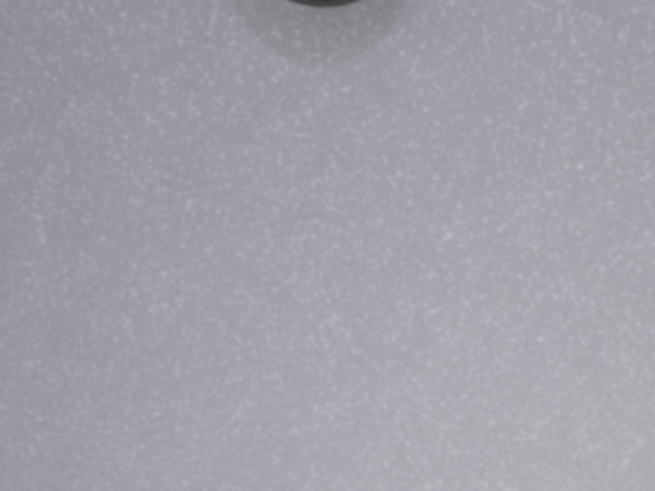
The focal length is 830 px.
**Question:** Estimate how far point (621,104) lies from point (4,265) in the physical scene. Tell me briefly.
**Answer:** Around 13.1 inches, point to point.

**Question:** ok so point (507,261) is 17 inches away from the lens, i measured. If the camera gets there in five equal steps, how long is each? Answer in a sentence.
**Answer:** It works out to 3.4 inches.

